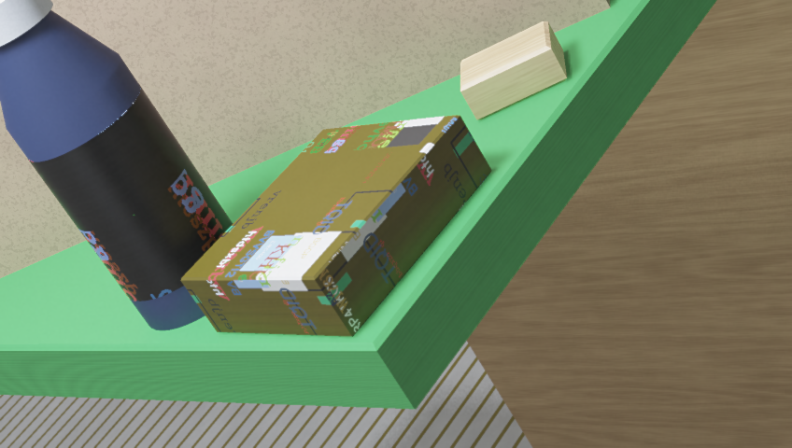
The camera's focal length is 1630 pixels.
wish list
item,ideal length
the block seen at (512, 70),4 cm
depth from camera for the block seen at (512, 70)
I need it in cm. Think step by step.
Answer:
Real size ~ 4.2 cm
Edge pixels: (462, 94), (560, 47)
Apparent size = sqrt((560 - 462)**2 + (94 - 47)**2) = 109 px
Distance from the camera = focal length * real size / apparent size = 1630 * 4.2 / 109 = 62.8 cm
